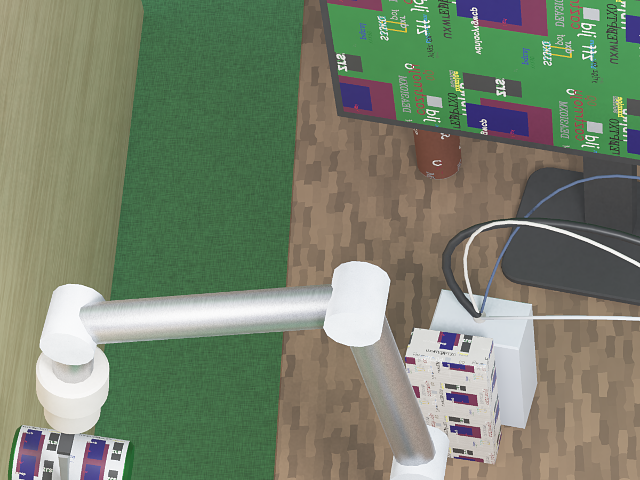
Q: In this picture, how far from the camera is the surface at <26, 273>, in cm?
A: 308 centimetres
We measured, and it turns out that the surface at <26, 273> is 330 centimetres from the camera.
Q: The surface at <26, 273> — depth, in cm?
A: 330 centimetres
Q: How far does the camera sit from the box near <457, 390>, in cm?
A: 273 centimetres
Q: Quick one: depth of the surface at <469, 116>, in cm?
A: 289 centimetres
